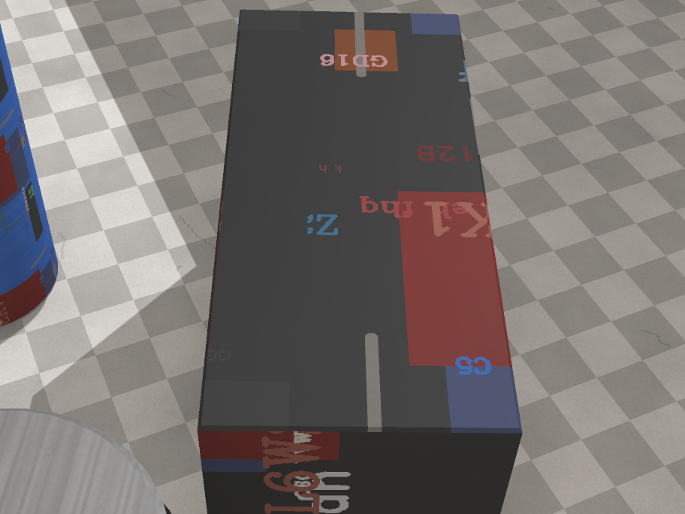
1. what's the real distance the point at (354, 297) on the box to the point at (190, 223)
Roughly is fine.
6in
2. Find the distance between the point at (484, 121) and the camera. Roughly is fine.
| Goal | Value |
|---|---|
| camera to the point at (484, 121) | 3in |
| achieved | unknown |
18in
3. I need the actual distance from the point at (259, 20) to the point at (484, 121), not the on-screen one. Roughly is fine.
6in
